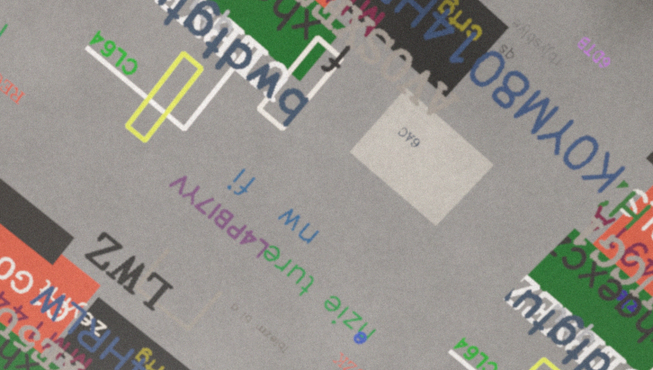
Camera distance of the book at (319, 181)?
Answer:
4.2 in
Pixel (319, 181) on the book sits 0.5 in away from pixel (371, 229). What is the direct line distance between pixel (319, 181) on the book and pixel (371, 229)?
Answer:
0.5 in
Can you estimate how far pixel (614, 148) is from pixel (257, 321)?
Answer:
2.8 in
